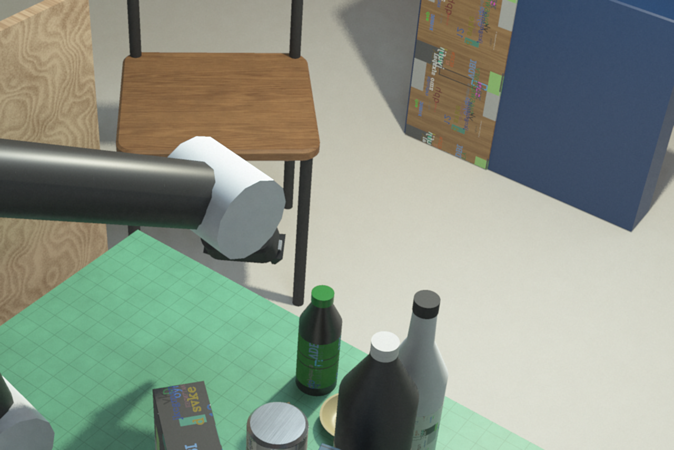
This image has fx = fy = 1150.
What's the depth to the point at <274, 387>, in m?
About 1.56 metres from the camera.
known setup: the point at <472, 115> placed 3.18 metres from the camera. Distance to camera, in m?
It's 3.18 metres away.
